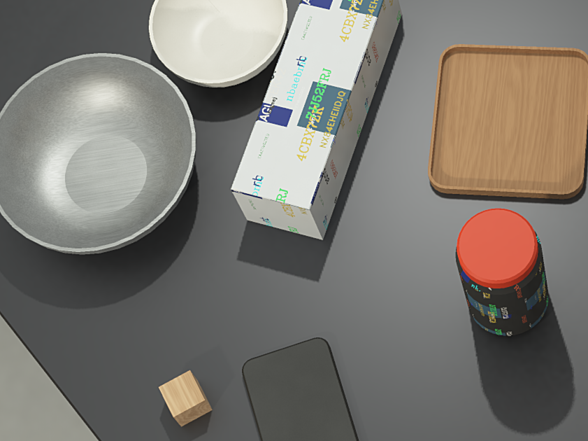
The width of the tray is 0.13 m.
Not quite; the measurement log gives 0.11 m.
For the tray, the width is 0.11 m.
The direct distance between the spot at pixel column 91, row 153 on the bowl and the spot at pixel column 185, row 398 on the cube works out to 0.21 m.
